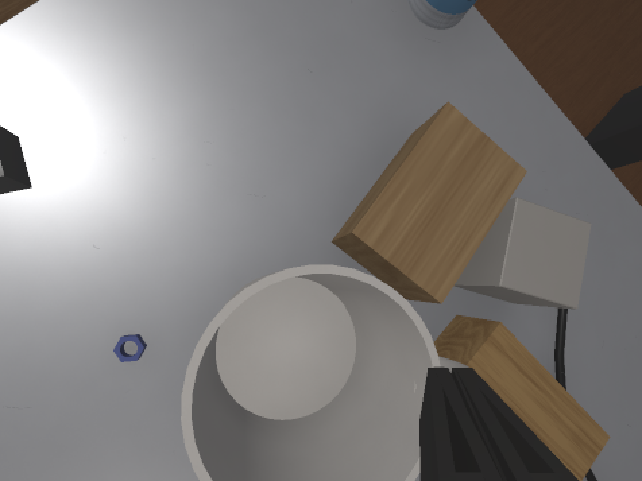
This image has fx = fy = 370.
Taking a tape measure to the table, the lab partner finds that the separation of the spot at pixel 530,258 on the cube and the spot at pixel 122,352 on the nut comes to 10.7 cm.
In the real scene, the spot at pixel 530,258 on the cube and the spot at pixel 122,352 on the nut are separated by 10.7 cm, point to point.
